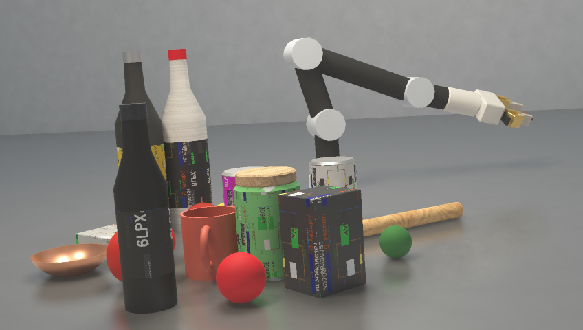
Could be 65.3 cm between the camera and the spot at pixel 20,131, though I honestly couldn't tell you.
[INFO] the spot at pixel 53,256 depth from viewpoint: 106.8 cm
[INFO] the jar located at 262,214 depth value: 91.5 cm
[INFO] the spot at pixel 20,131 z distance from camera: 399.4 cm
